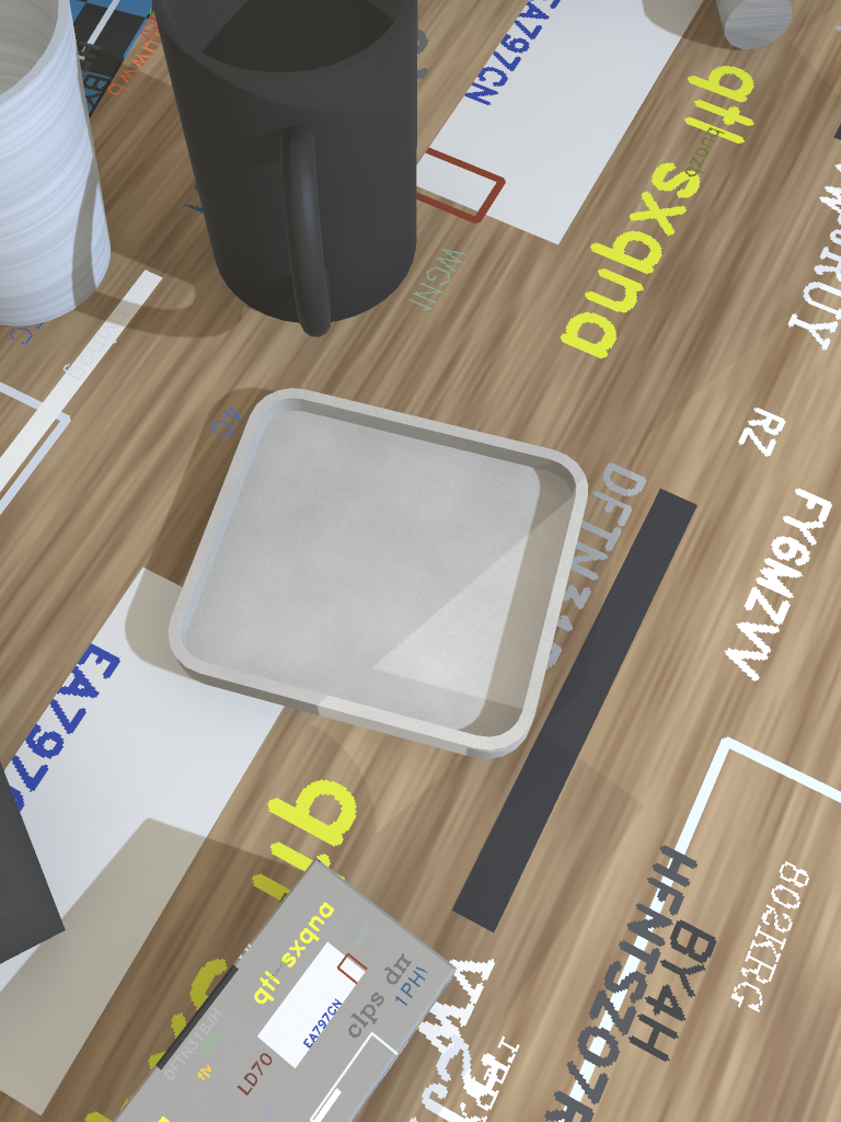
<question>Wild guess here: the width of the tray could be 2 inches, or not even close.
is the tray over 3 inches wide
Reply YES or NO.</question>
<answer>YES</answer>
